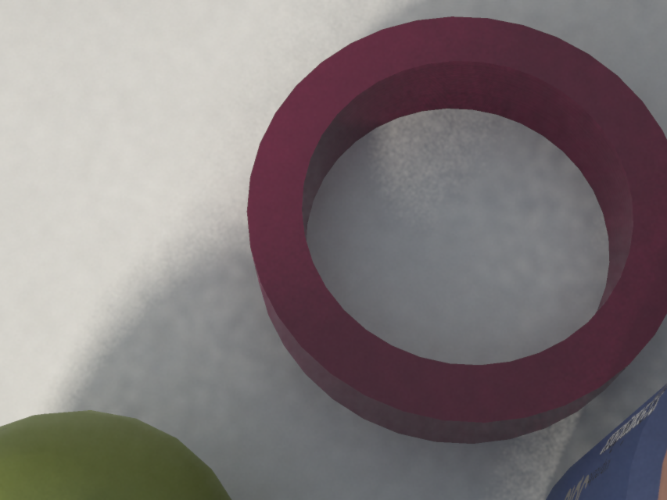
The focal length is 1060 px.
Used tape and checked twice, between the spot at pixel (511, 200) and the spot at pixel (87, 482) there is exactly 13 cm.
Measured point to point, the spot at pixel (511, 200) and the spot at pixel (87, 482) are 13 cm apart.
